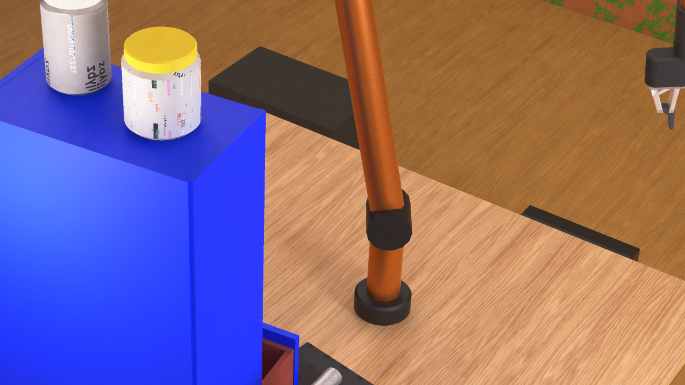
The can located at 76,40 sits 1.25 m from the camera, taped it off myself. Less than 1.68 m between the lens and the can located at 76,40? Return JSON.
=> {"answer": true}
